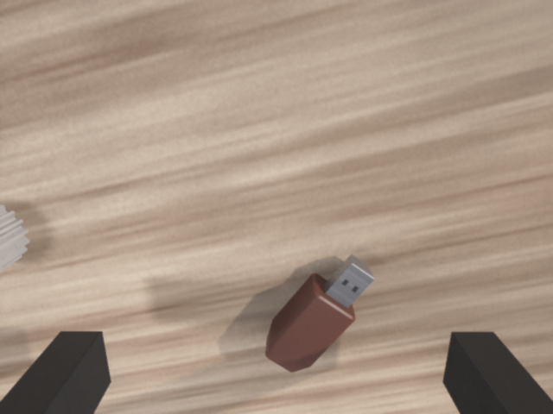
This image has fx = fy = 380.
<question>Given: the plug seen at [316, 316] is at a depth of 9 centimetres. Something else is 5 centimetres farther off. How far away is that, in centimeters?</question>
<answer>That comes to 14 centimetres.</answer>
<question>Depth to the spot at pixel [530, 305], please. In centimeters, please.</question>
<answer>9.9 centimetres from the camera.</answer>
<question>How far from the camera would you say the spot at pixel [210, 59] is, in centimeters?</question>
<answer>8.2 centimetres.</answer>
